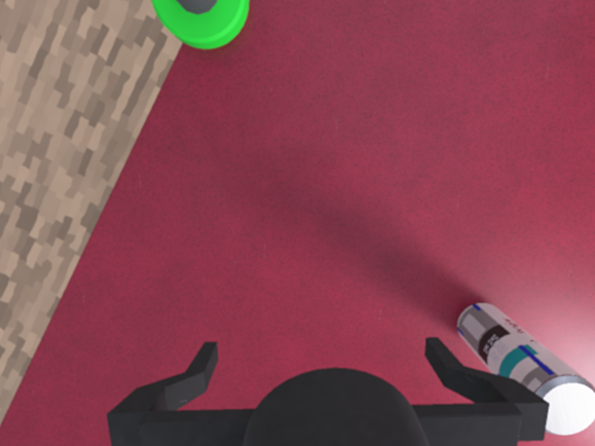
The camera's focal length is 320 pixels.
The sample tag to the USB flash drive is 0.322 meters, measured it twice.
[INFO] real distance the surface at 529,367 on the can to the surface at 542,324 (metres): 0.147
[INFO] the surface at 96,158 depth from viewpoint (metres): 1.221
